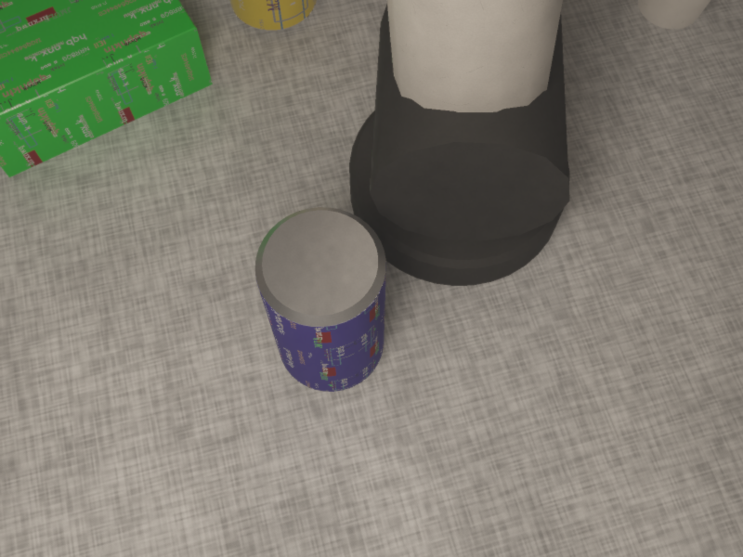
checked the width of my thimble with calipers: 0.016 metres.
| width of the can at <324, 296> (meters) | 0.062 |
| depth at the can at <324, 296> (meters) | 0.41 |
